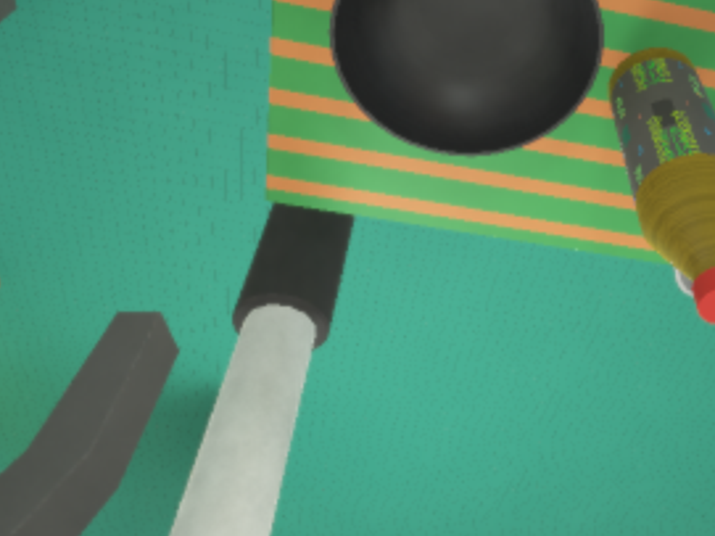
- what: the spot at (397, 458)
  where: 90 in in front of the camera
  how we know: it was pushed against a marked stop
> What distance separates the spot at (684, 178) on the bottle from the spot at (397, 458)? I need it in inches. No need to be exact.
82
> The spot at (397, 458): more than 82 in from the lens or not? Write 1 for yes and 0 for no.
1
